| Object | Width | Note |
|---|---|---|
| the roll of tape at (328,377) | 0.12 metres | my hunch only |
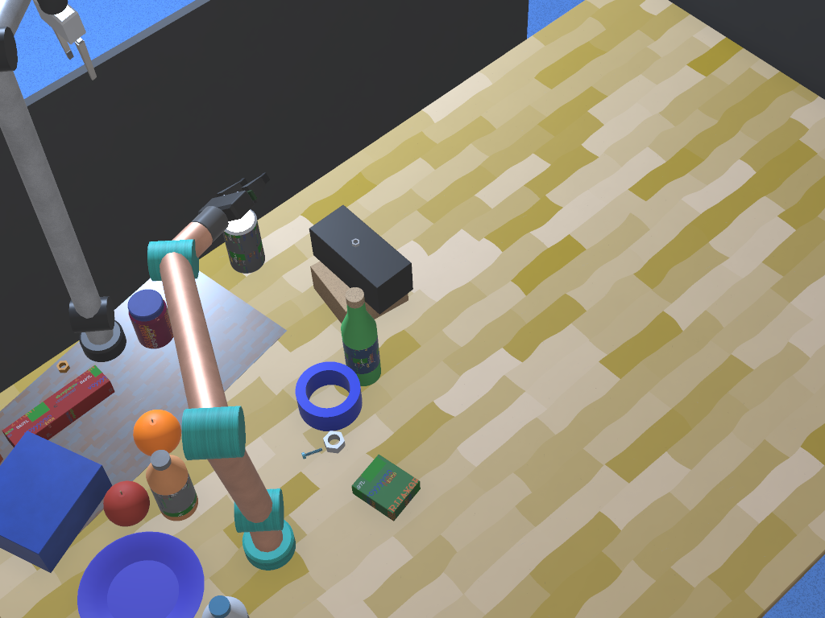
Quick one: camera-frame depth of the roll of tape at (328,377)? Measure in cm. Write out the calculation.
Physical span: about 10.7 cm
Edge pixels: (297, 401), (360, 392)
Span in the image = sqrt((360 - 297)^2 + (401 - 392)^2) = 64 px
Focal length: about 1240 px
Depth = focal length * physical span / span in the image = 1240 * 10.7 / 64 = 207.3 cm
